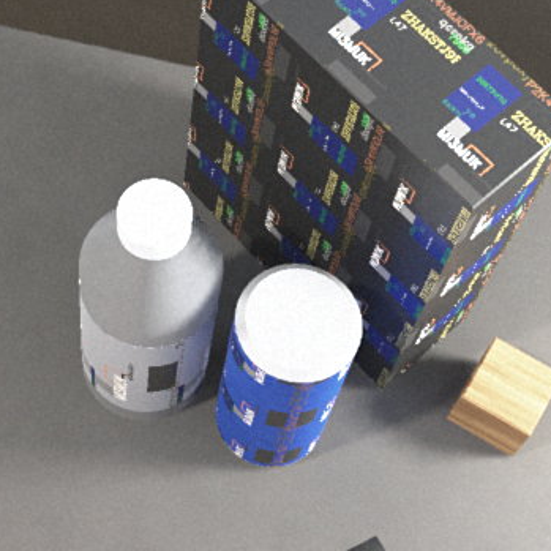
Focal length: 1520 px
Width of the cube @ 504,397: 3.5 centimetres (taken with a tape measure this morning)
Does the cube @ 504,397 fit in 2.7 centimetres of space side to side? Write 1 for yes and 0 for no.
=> 0
